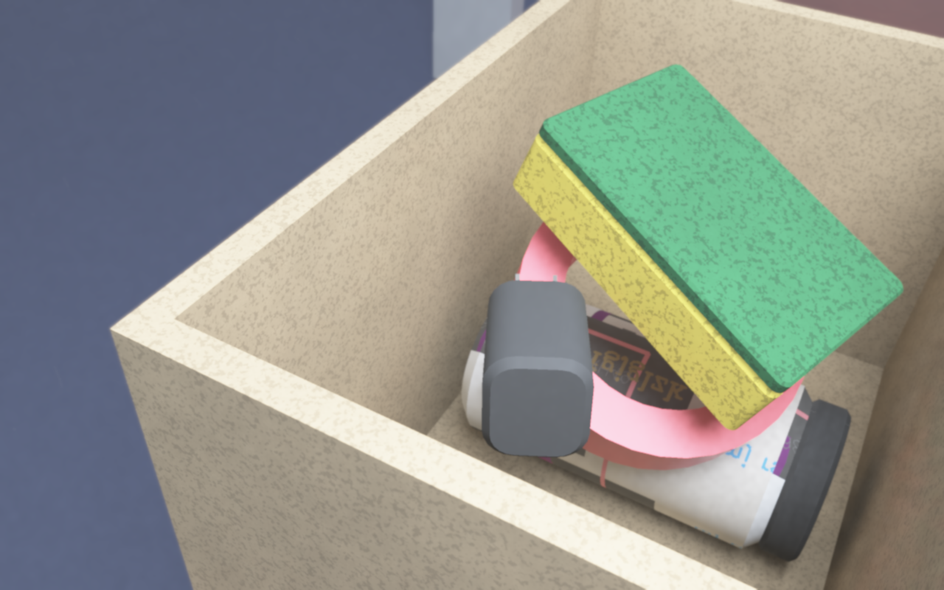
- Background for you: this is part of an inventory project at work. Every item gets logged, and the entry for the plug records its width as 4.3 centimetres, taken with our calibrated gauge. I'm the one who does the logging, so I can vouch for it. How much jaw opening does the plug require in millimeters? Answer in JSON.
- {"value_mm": 43}
